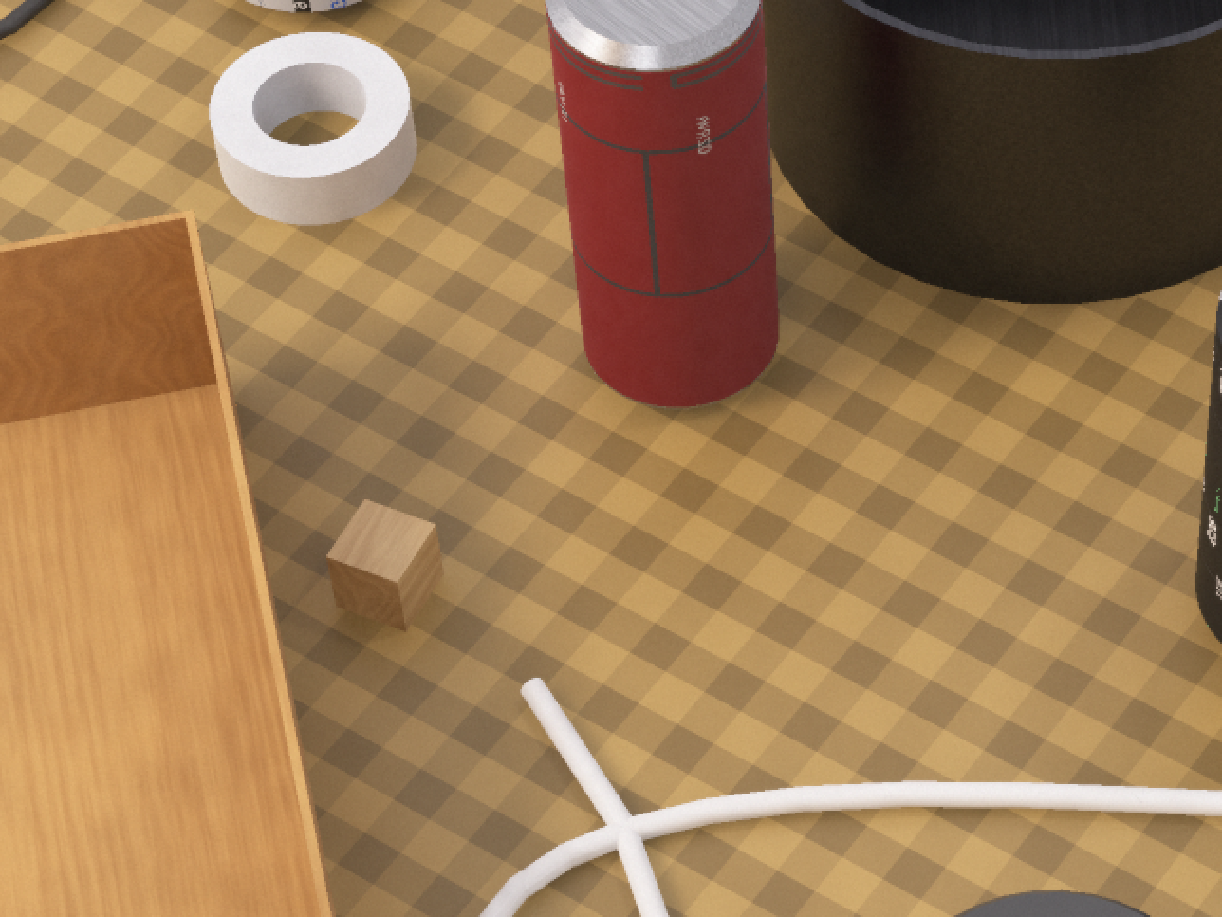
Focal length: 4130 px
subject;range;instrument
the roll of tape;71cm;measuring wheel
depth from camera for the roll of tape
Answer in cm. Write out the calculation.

Depth = 71.0 cm (your figure)
Answer: 71.0 cm
